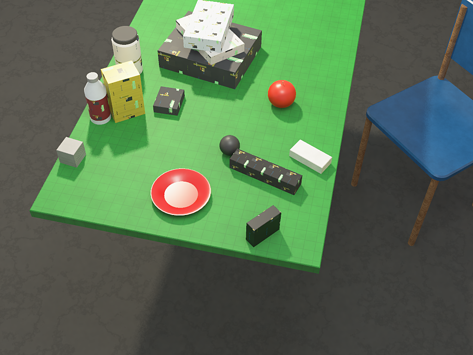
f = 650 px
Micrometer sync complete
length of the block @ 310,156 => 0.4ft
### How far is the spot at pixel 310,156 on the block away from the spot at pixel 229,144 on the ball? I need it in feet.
0.8ft

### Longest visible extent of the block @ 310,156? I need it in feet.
0.4ft

